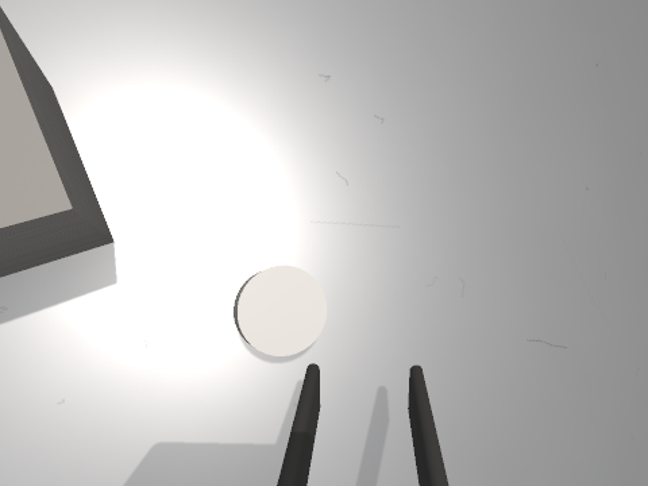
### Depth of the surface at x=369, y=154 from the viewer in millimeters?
200

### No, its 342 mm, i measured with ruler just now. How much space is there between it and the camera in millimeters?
342

